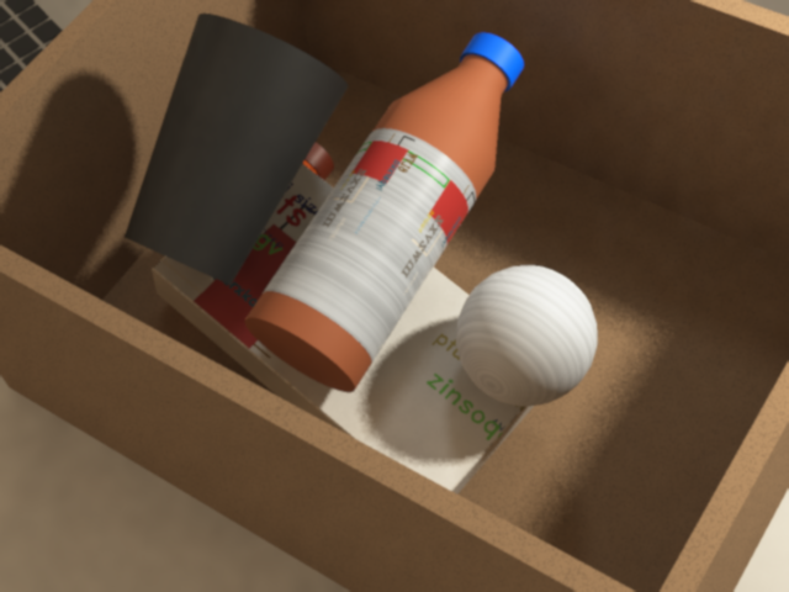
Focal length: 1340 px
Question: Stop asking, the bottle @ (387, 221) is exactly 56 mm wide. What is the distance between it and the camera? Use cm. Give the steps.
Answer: Real size = 5.6 cm (from the question)
Edge pixels: (347, 169), (450, 238)
Size in the image = √((450 - 347)² + (238 - 169)²) = 124 px
Depth = focal length × real size / size in the image = 1340 × 5.6 / 124 = 60.5 cm
